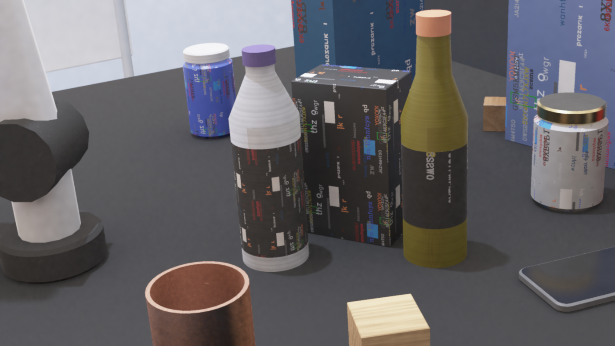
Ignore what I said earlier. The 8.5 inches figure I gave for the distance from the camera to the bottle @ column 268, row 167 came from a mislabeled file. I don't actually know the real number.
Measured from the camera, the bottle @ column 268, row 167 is 30 inches away.
